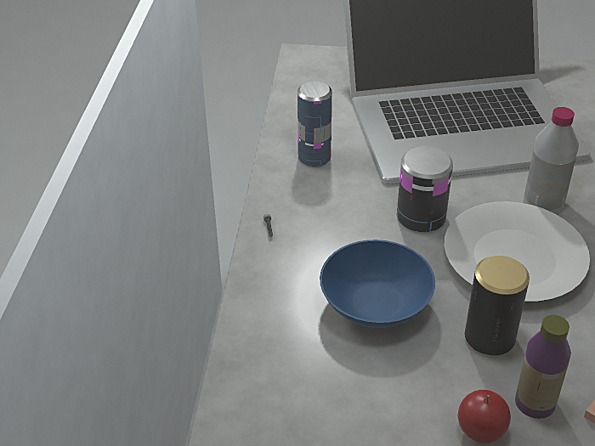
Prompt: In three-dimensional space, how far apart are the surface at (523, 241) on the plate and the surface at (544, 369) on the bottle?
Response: About 319 millimetres apart.

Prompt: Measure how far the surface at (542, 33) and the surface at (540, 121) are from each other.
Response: roughly 1762 millimetres

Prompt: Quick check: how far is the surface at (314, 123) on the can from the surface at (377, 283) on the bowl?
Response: It's about 285 millimetres.

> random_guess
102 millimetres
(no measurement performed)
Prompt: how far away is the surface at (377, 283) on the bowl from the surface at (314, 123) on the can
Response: Just about 285 millimetres.

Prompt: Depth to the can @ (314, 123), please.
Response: I'd estimate 1367 millimetres.

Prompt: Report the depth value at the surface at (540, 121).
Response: 1497 millimetres or so.

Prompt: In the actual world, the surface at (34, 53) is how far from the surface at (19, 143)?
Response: Roughly 510 millimetres in a straight line.

